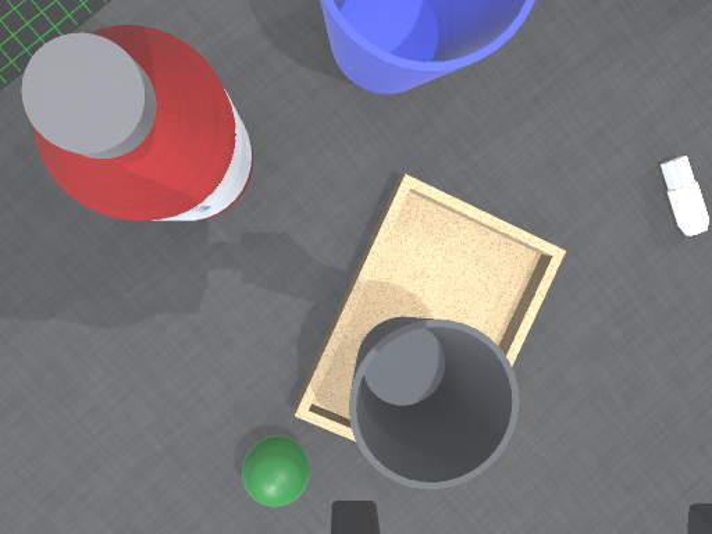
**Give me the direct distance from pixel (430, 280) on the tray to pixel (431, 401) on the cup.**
2.5 in

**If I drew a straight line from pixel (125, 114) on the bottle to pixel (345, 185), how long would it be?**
6.8 in

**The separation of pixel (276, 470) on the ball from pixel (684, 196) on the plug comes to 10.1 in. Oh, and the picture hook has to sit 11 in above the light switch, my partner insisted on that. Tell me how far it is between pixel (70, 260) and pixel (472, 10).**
9 in

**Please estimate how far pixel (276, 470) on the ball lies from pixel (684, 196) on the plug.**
10.1 in

